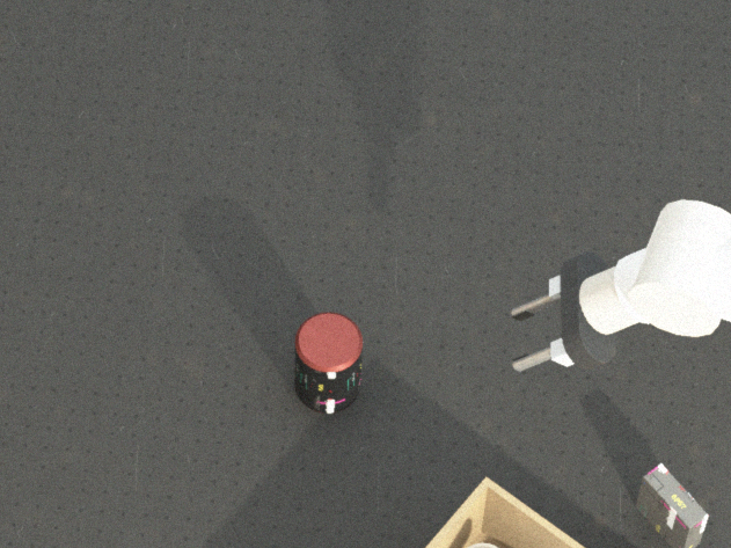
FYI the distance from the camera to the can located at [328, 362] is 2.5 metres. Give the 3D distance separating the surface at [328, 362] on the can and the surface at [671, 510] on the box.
0.3 metres
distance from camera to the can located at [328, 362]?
The depth is 2.5 metres.
